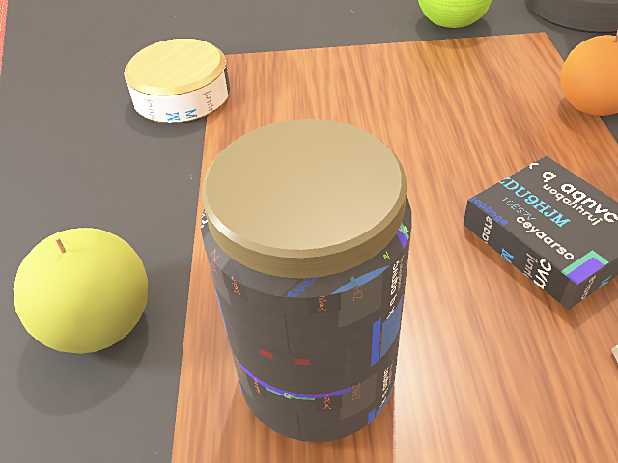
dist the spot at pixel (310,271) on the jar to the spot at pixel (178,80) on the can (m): 0.323
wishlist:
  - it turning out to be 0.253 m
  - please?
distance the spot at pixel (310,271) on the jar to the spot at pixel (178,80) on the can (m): 0.323
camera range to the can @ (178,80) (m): 0.486
